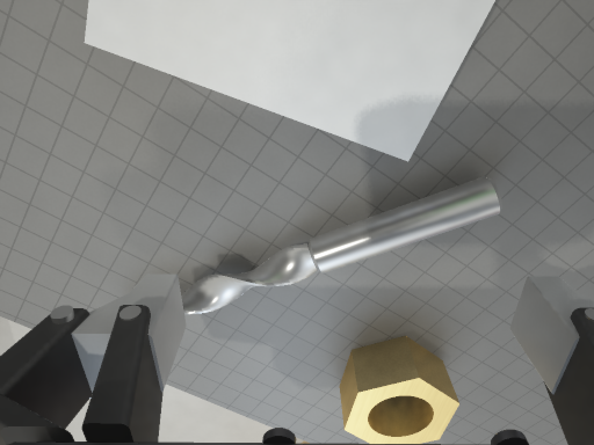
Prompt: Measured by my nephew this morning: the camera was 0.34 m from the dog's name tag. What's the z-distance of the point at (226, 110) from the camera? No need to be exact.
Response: ~0.12 m.

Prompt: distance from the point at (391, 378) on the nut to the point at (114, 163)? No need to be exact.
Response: ~0.12 m.

